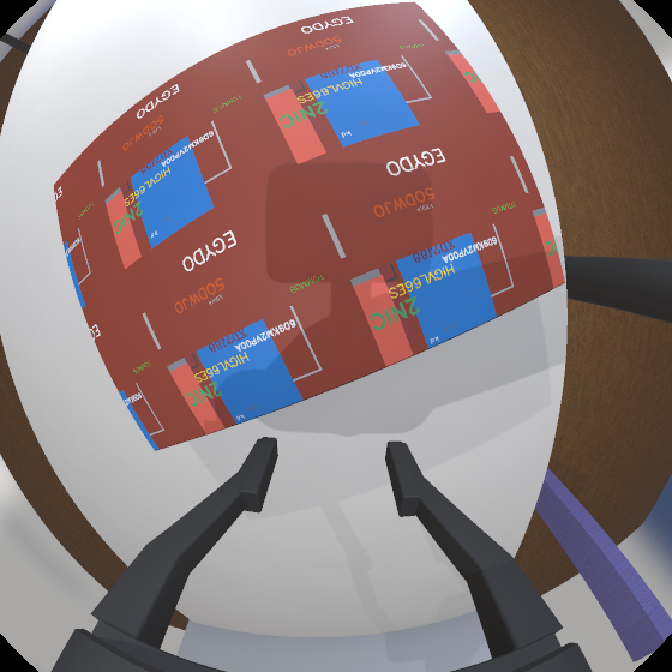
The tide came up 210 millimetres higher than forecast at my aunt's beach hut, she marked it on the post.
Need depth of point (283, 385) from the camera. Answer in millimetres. 110 millimetres
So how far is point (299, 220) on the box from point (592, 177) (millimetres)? 1714 millimetres
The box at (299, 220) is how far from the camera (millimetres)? 96 millimetres
